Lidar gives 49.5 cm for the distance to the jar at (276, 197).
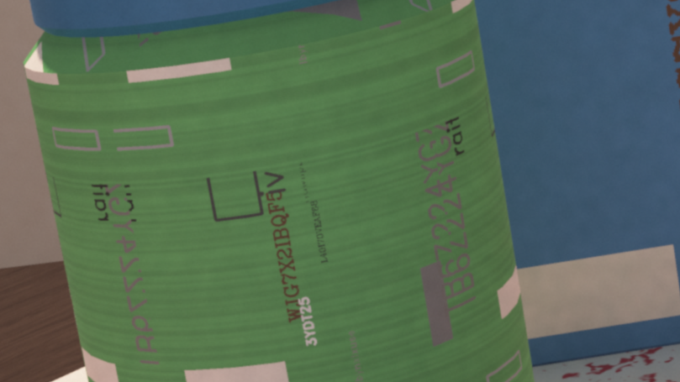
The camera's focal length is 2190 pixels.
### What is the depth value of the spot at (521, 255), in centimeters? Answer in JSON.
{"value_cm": 64.8}

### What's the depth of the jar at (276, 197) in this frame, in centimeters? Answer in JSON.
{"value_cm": 49.5}

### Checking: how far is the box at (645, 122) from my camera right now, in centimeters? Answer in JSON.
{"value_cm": 63.8}

